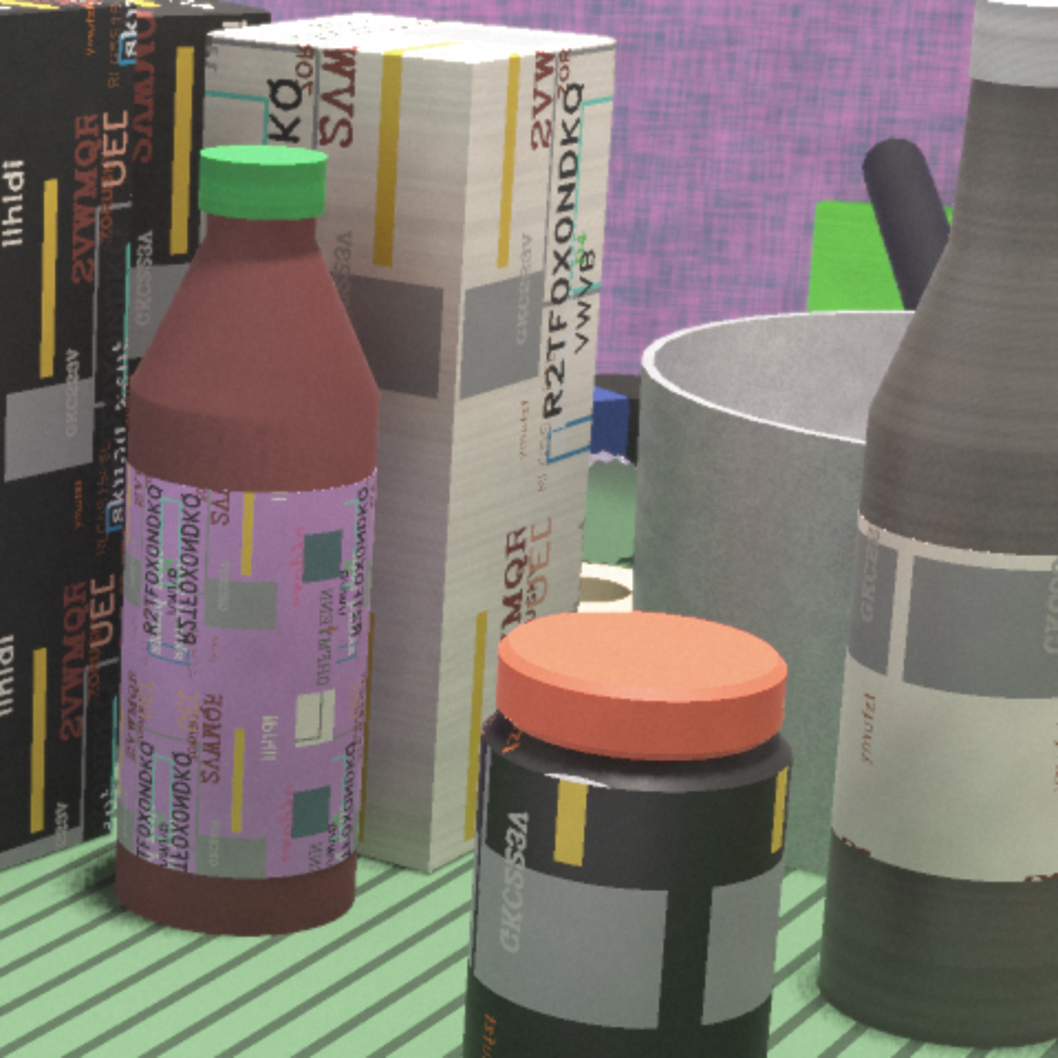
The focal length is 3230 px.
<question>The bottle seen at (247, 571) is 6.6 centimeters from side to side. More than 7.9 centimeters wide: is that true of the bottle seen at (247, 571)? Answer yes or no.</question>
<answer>No.</answer>
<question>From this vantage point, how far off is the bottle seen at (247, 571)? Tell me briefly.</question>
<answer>85.6 centimeters.</answer>
